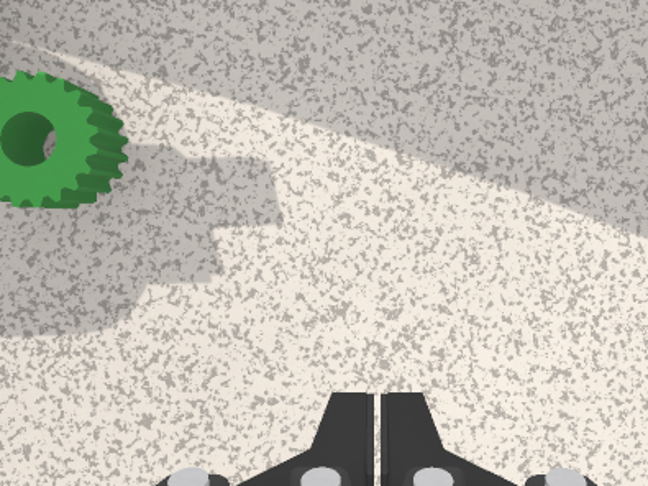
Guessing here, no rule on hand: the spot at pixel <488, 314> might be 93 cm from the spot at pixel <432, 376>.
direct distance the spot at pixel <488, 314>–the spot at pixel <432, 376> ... 1.9 cm
